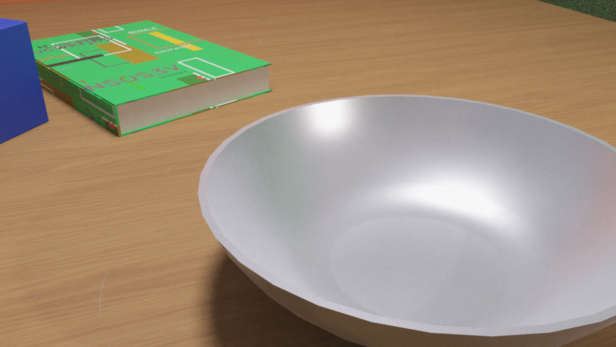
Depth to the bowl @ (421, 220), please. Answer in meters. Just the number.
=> 0.285
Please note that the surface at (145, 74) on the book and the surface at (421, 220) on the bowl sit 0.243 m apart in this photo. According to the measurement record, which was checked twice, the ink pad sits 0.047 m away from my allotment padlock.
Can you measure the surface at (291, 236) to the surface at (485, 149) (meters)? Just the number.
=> 0.114
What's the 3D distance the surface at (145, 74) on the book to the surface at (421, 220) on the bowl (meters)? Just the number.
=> 0.243
